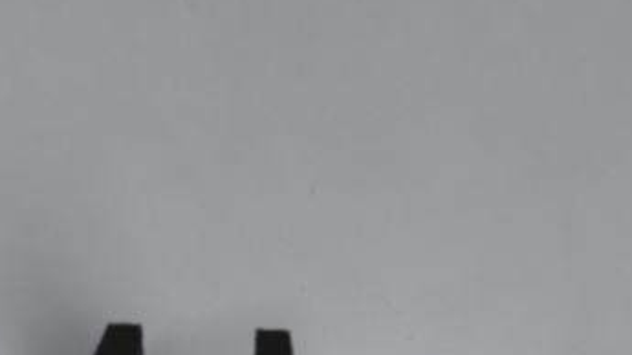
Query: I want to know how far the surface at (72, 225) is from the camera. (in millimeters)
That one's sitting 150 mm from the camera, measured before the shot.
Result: The depth is 150 mm.
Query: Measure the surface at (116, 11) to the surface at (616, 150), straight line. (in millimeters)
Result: I get 88 mm.
